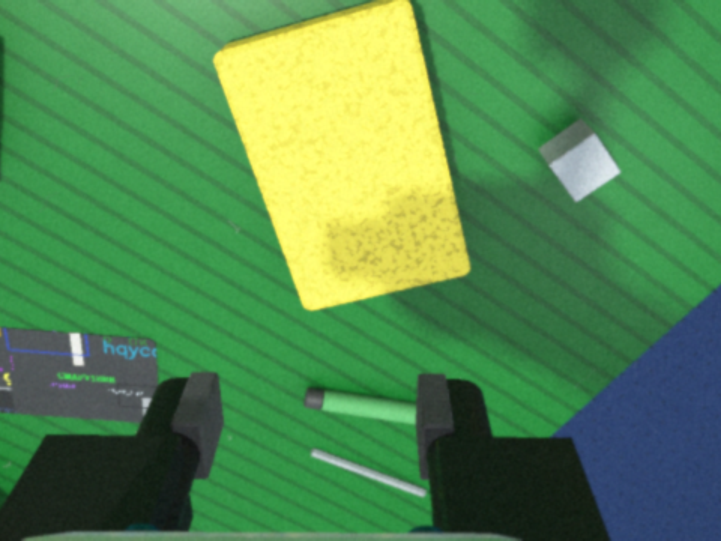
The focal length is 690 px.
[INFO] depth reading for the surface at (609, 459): 55.5 inches
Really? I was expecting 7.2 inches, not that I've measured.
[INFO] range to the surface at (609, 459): 55.5 inches
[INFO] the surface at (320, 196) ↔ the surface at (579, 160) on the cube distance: 4.1 inches
